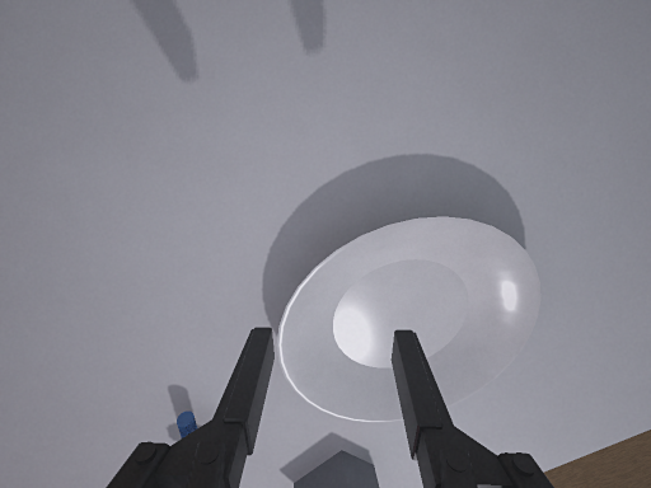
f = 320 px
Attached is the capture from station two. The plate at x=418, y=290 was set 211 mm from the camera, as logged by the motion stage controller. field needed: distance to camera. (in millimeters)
211 mm
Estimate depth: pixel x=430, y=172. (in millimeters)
177 mm
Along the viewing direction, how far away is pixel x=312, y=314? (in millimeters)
198 mm
